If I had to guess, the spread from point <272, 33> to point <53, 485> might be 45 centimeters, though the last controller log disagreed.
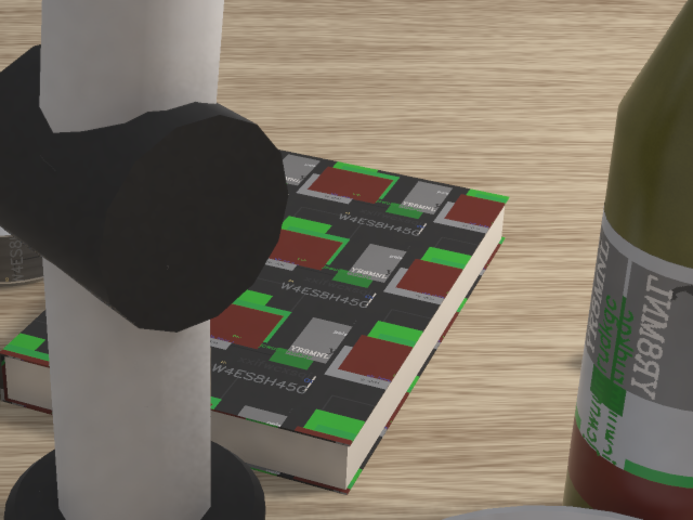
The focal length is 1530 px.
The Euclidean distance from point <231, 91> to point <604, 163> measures 24 centimeters.
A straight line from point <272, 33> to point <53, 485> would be 55 centimeters long.
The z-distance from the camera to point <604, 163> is 90 centimeters.
